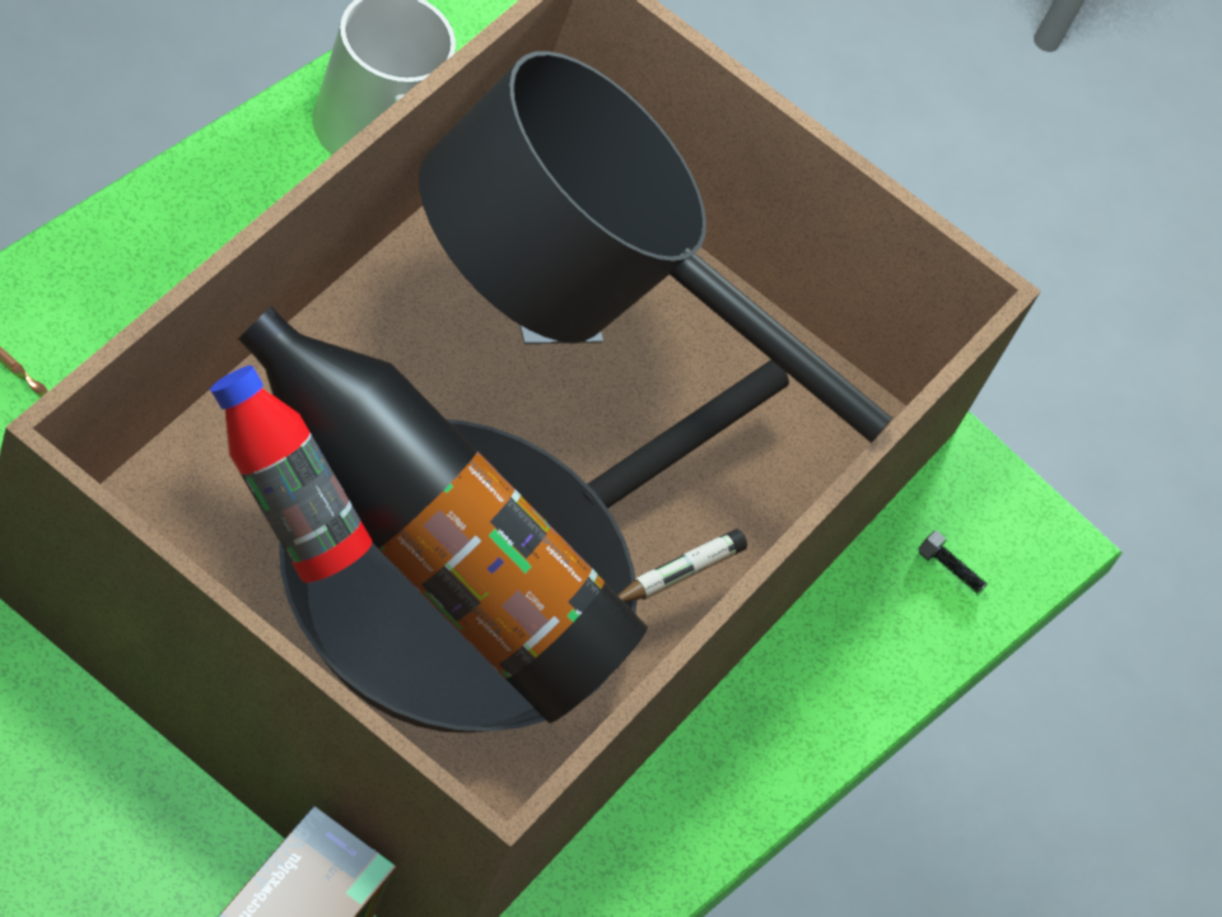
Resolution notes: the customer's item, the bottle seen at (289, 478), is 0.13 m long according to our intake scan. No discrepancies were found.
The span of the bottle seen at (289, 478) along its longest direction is 0.13 m.
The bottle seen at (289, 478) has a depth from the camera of 2.08 m.
